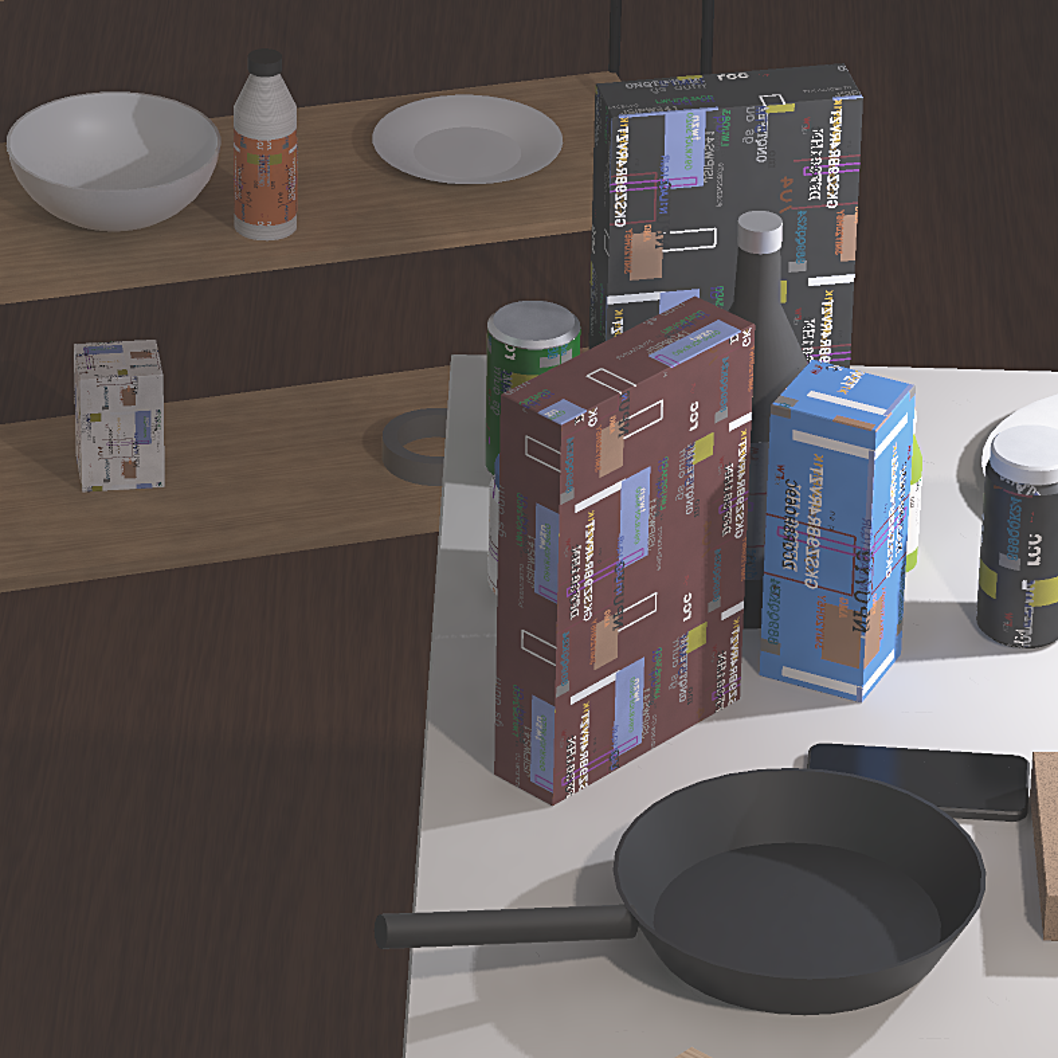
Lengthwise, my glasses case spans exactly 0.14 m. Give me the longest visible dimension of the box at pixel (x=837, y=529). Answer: 0.23 m
